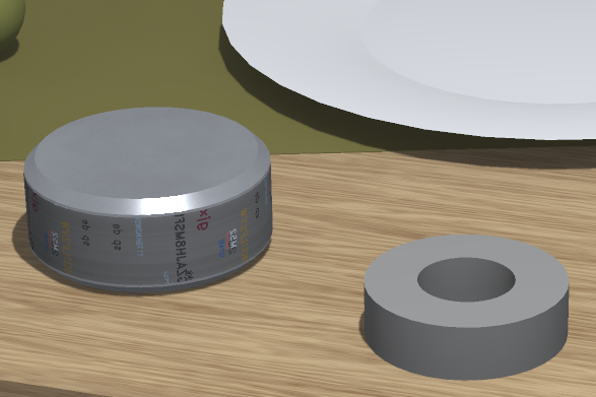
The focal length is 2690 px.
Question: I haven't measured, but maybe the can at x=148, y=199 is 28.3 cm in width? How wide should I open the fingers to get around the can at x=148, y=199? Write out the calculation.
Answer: Depth ~ 92.1 cm
Edges: (25, 204), (271, 194)
Span in pixels = sqrt((271 - 25)**2 + (204 - 194)**2) = 246 px
Physical span = depth * span in pixels / focal length = 92.1 * 246 / 2690 = 8.4 cm
